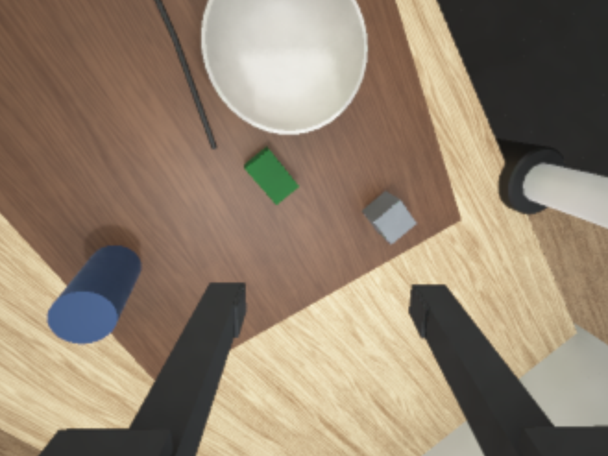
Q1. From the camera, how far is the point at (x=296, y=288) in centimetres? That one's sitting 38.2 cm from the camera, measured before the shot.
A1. 38.2

